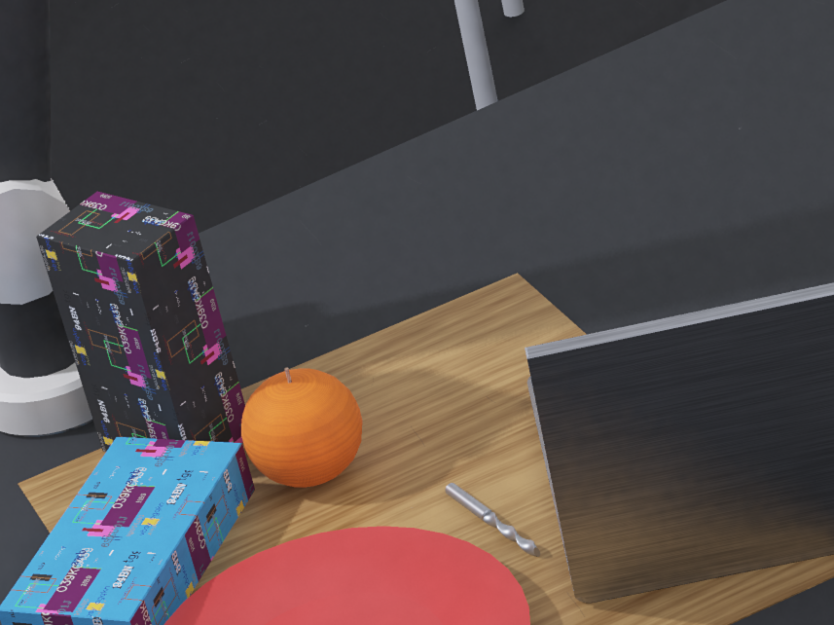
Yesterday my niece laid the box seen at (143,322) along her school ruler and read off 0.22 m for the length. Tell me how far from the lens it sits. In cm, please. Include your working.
Real size ≈ 22.0 cm (your figure)
Opposite edges: (106, 193), (173, 439)
Apparent size = √((173 - 106)² + (439 - 193)²) = 255 px
Focal length ≈ 2780 px
Distance = focal length · real size / apparent size = 2780 · 22.0 / 255 = 239.8 cm
